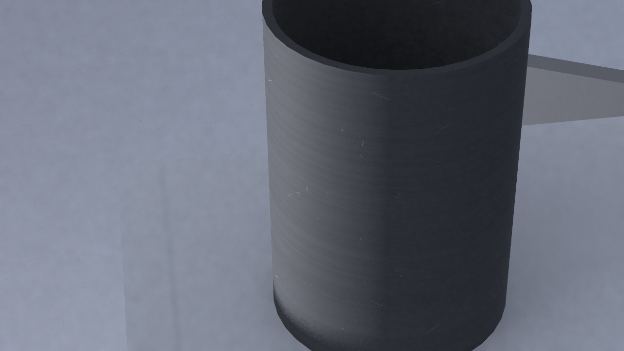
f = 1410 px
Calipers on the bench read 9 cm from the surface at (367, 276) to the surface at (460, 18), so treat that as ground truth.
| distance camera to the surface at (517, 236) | 50 cm |
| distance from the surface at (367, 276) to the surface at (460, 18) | 9 cm |
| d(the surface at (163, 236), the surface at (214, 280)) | 3 cm |
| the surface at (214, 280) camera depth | 49 cm |
